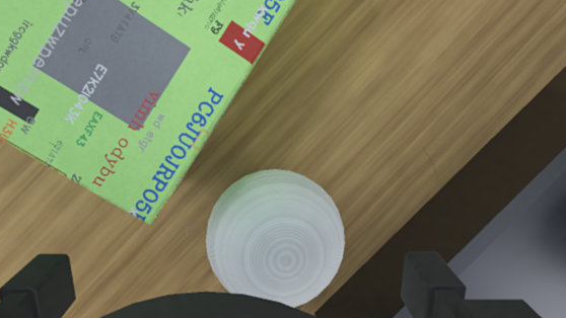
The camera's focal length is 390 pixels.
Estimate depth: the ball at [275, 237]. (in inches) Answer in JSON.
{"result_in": 5.3}

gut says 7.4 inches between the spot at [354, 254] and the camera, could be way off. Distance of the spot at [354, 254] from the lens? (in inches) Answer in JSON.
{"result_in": 7.9}

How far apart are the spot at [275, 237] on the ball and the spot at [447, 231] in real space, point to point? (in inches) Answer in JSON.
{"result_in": 3.3}

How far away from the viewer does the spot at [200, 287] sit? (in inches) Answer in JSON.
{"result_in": 7.4}

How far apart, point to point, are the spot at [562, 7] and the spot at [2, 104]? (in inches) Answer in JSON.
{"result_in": 9.7}

